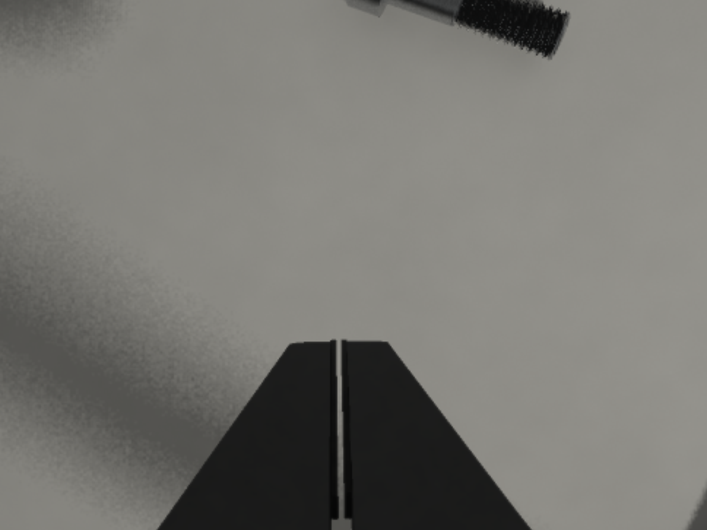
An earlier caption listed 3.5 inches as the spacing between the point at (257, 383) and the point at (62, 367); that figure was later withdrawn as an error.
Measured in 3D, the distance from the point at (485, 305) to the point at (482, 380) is 1.2 inches.
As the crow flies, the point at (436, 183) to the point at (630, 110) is 2.7 inches.
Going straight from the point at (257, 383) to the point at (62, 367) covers 3.4 inches.
